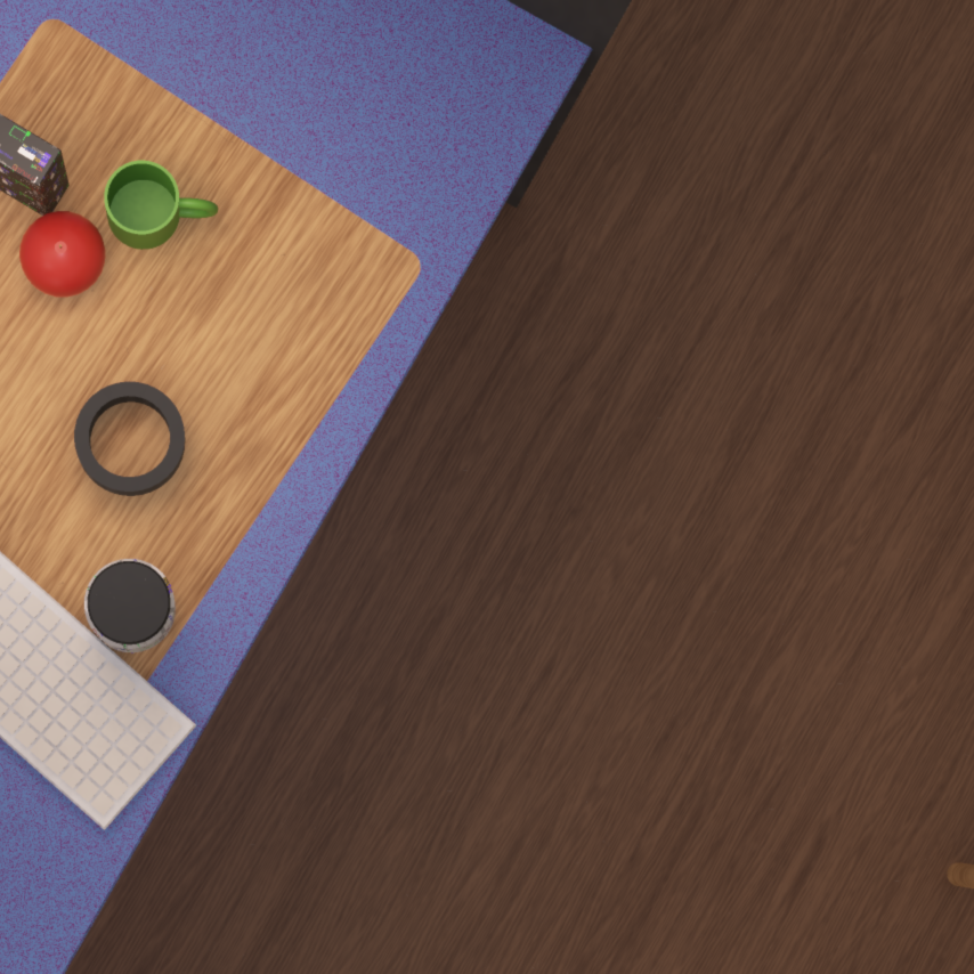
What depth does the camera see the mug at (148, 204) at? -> 9.7 feet
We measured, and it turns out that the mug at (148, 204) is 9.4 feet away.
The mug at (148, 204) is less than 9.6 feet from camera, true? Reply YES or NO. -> YES
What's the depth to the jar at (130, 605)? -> 8.9 feet
